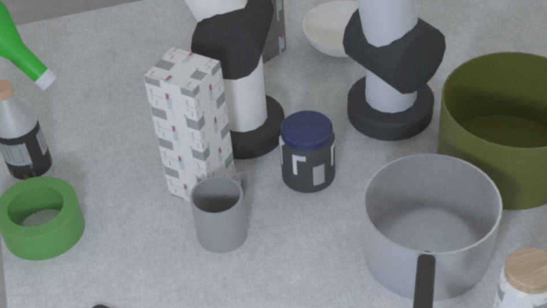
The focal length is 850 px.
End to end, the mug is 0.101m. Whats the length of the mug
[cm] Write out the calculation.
True size = 10.1 cm (as stated)
There's nothing to calculate: the length is 10.1 cm.
